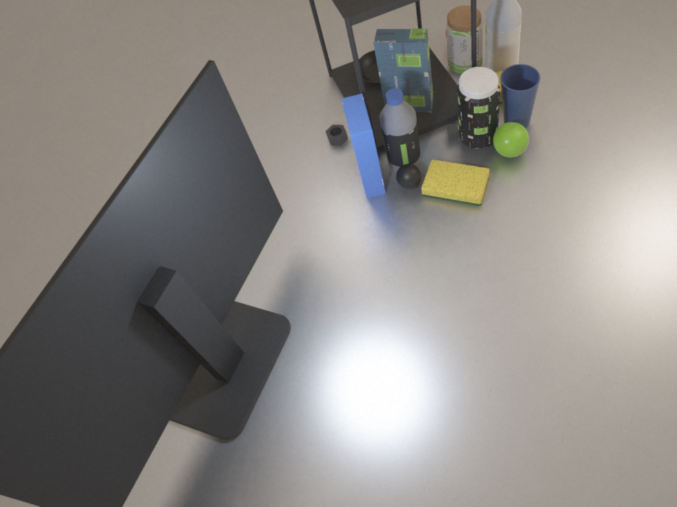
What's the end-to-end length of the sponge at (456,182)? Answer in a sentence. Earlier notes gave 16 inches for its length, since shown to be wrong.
It measures roughly 4.5 inches.

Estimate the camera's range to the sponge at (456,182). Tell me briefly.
Roughly 44.9 inches from the viewpoint.

